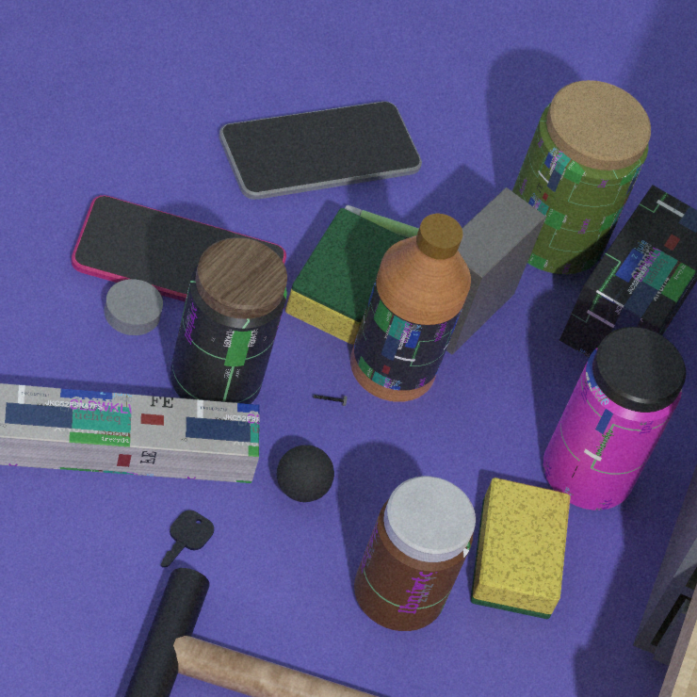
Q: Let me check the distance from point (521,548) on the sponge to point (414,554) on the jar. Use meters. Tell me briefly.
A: Close to 0.13 m.
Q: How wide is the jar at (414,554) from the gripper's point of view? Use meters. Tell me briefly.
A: Approximately 0.06 m.
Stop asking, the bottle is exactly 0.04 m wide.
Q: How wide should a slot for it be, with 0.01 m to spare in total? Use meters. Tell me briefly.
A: That would be 0.05 m.
